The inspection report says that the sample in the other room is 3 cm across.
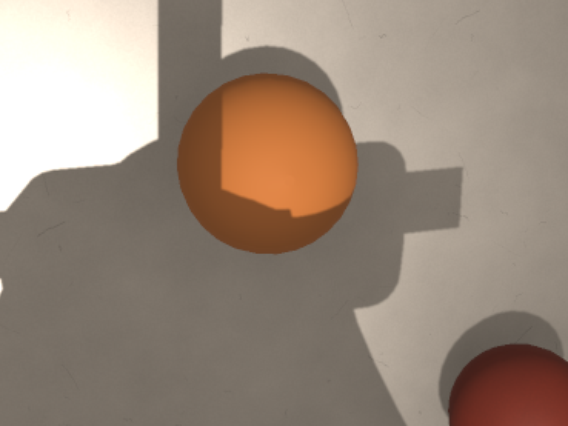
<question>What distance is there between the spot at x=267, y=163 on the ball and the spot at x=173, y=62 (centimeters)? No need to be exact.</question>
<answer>6</answer>
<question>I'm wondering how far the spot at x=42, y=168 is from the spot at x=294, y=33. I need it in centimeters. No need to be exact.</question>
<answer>10</answer>
